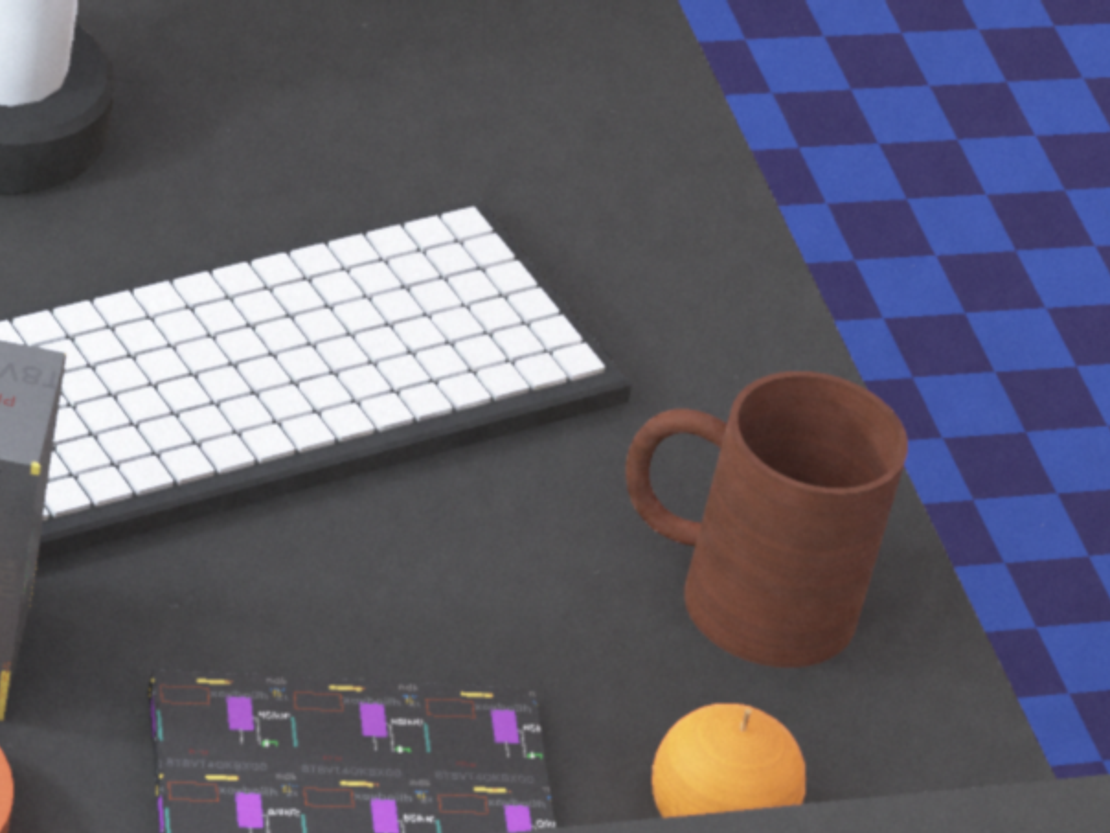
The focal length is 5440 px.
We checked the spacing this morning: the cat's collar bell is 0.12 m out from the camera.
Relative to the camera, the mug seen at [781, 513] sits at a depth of 2.17 m.
